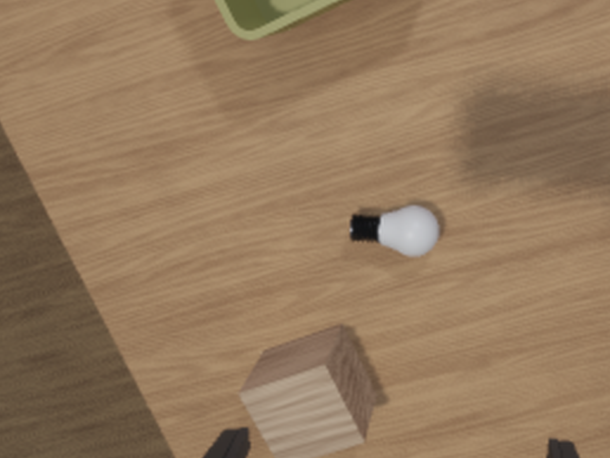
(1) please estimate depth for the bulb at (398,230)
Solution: ~41 cm
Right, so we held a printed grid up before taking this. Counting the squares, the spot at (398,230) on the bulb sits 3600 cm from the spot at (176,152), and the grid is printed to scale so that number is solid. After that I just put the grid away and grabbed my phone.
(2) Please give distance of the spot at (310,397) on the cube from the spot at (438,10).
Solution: ~22.2 cm
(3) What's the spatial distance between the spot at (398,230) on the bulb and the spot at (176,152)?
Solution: That 3600 cm doesn't fit this picture. I'd estimate 13.7 cm.
